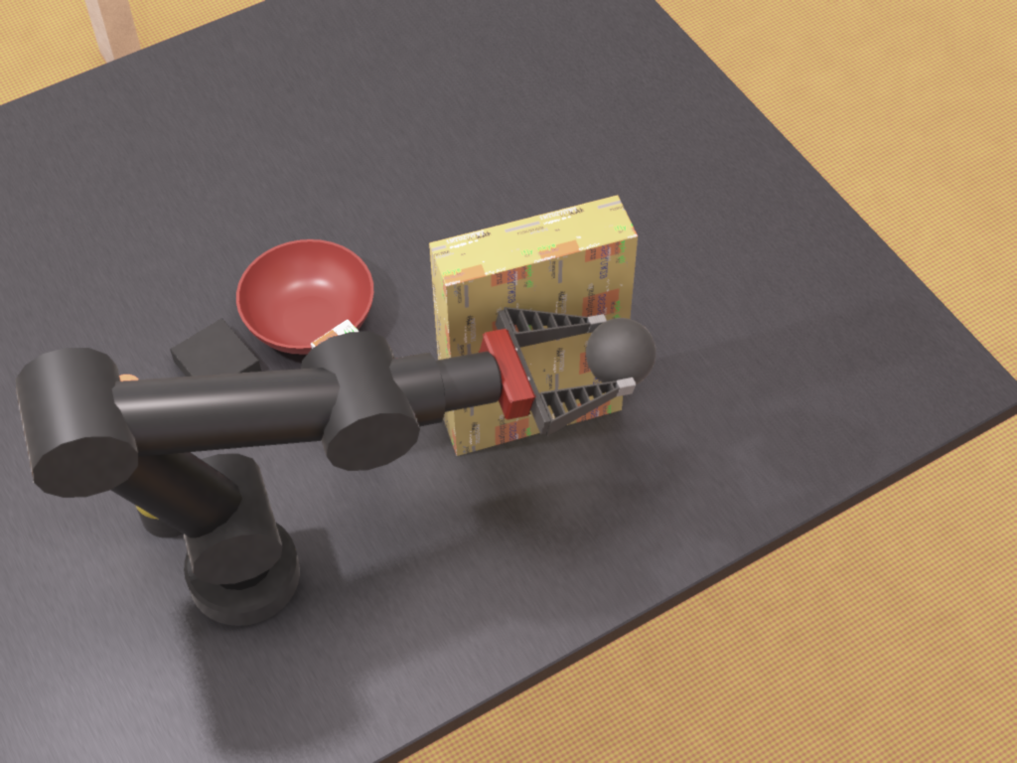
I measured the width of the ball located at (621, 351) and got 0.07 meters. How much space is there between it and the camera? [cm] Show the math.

True size ≈ 7.0 cm (your figure)
Edge pixels: (586, 348), (655, 352)
Apparent size = √((655 - 586)² + (352 - 348)²) = 69 px
Focal length ≈ 1590 px
Distance from the camera = focal length × true size / apparent size = 1590 × 7.0 / 69 = 161.3 cm
